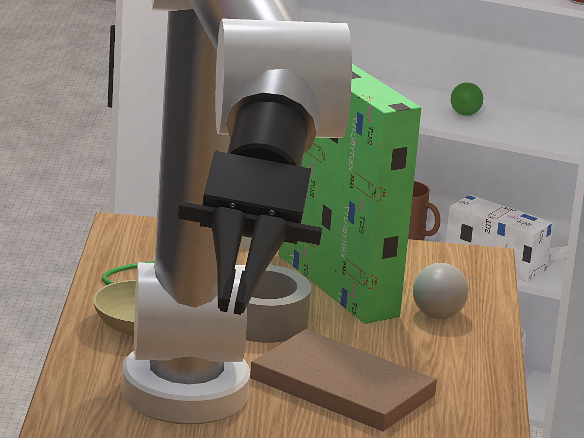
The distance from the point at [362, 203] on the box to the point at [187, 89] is 0.42 metres.
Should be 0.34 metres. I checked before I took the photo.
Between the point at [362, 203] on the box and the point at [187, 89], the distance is 0.34 metres.
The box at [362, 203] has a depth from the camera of 2.01 metres.
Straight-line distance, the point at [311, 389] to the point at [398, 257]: 0.2 metres.
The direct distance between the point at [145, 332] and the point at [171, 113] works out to 0.2 metres.
